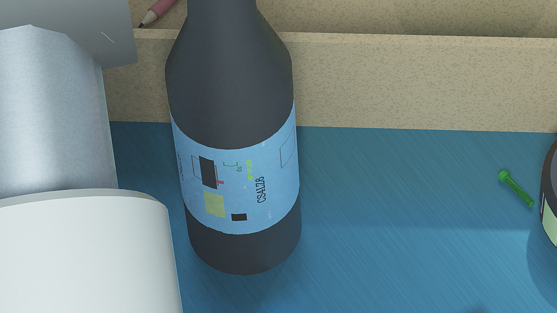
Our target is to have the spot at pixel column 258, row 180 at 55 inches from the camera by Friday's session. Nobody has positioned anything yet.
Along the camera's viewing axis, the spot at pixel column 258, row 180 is 39 inches out.
